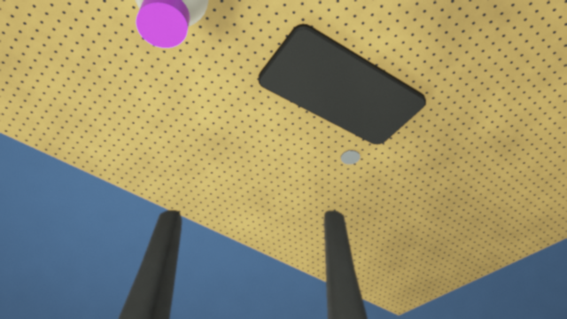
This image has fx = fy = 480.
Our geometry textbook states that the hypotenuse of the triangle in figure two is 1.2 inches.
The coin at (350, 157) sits 21.4 inches from the camera.
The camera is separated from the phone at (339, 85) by 18.3 inches.
